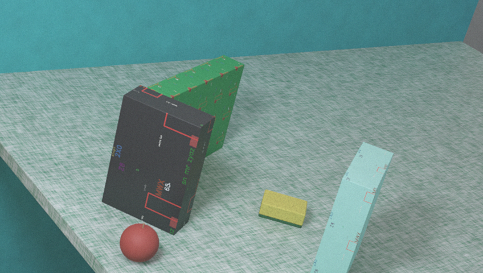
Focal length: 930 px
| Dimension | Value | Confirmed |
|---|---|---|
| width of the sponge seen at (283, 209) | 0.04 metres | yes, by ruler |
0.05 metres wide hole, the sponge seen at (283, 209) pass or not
yes
